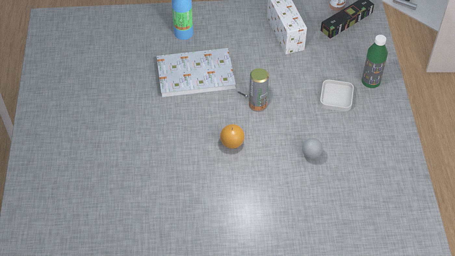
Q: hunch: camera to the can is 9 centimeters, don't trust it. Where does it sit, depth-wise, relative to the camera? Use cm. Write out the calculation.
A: Actual size ≈ 5.2 cm
Endpoints: (249, 89), (267, 90)
Size in the image = √((267 - 249)² + (90 - 89)²) = 18 px
Focal length ≈ 730 px
Depth = focal length · actual size / size in the image = 730 · 5.2 / 18 = 210.9 cm
